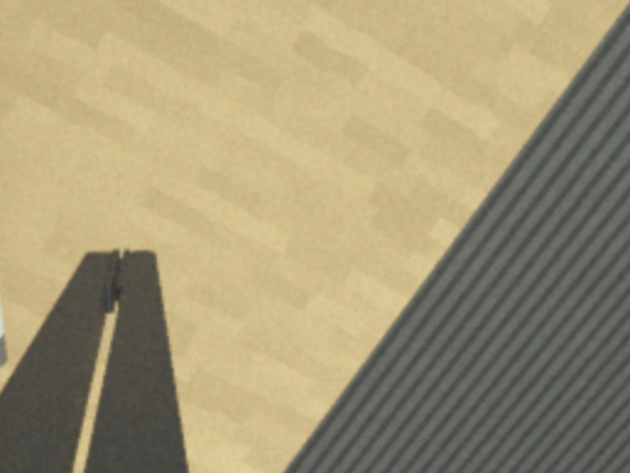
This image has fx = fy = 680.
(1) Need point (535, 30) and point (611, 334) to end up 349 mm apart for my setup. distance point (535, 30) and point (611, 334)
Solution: About 1028 mm
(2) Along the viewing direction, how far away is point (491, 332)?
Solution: About 1157 mm
